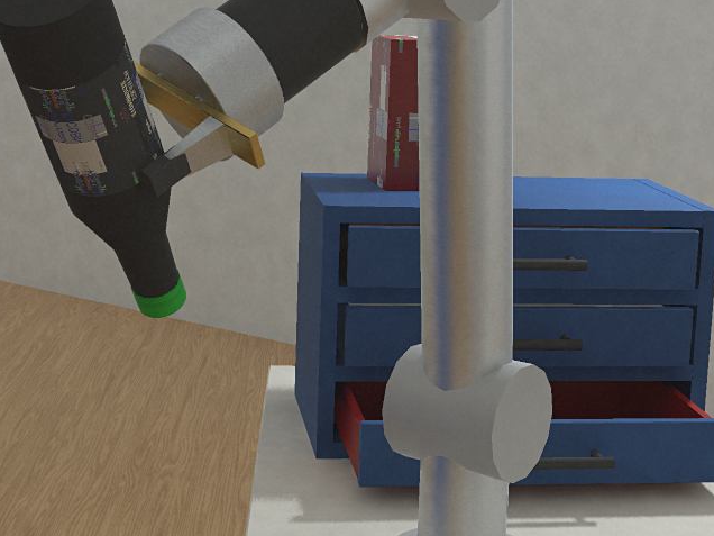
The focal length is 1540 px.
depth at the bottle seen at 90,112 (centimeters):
79.5
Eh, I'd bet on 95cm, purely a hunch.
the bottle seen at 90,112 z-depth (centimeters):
79.5
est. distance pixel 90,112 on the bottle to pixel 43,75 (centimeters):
3.2
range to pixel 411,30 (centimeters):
448.1
